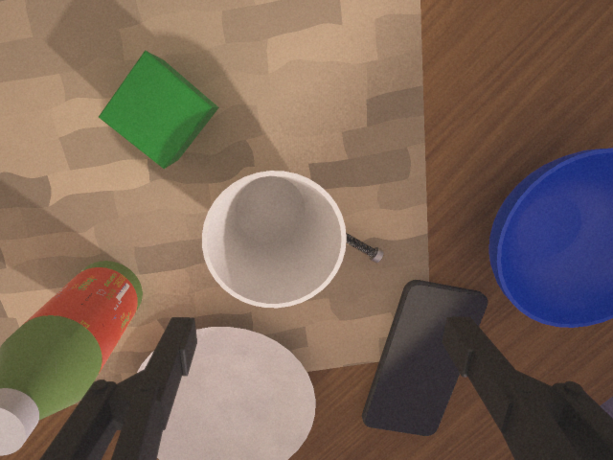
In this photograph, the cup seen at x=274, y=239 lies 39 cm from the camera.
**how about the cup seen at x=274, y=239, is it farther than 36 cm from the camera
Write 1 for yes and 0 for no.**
1

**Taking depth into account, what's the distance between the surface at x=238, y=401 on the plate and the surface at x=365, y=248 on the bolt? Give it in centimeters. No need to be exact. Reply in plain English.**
It comes to 22 cm.

